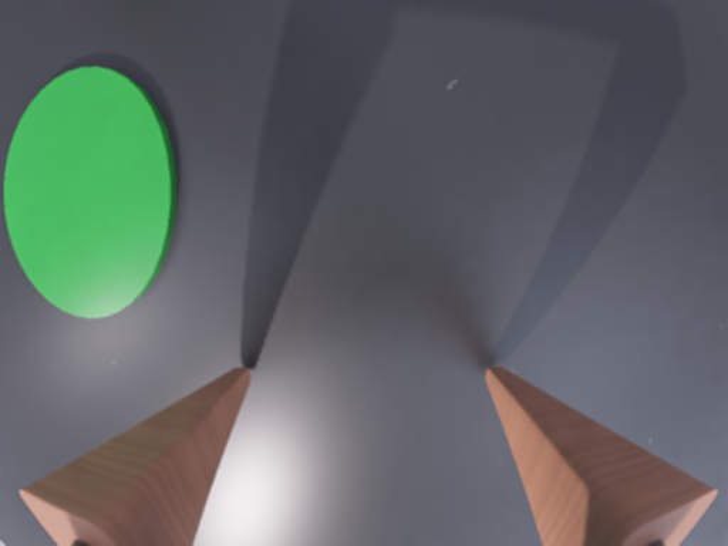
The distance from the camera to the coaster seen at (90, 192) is 0.099m.
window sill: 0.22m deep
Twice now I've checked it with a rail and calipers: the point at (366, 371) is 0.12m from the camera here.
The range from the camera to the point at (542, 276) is 0.111m.
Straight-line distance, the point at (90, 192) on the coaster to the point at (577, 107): 0.169m.
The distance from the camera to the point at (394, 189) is 0.104m.
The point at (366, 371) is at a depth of 0.12m.
